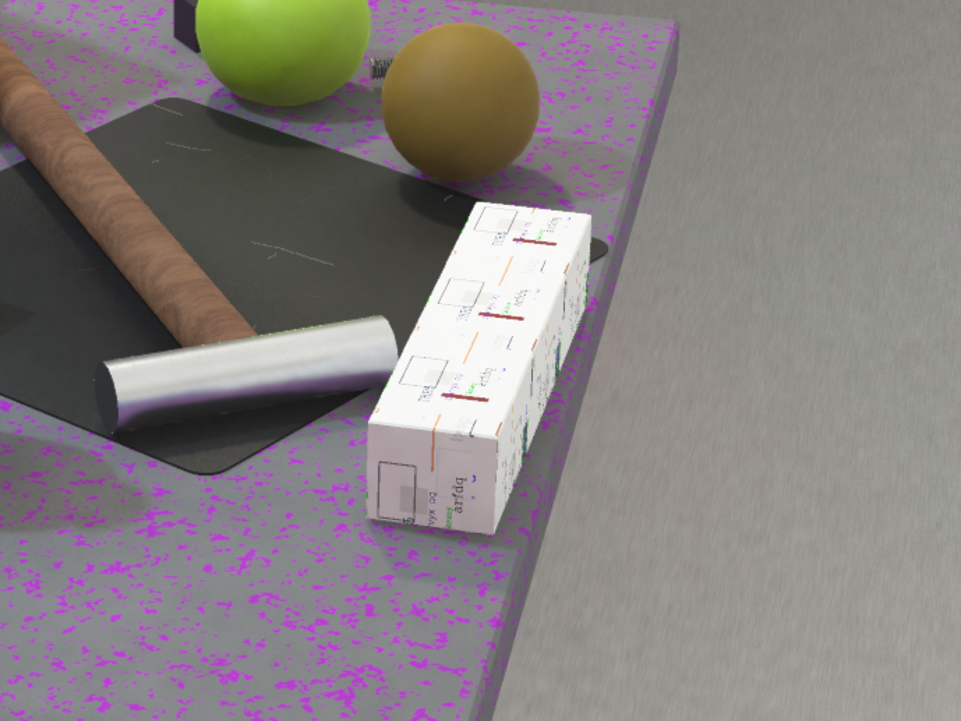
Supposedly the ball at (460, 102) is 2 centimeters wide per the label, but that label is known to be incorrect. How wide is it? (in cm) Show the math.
Distance: about 154.0 cm
Opposite edges: (382, 101), (539, 101)
Size in pixels = 539 - 382 = 157 px
Focal length: about 3710 px
Actual size = distance * size in pixels / focal length = 154.0 * 157 / 3710 = 6.5 cm
